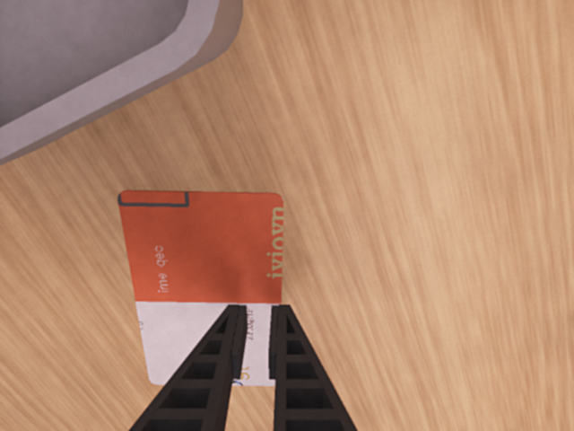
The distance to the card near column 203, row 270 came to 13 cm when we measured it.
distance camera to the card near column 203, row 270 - 13 cm
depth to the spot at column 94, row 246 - 12.7 cm
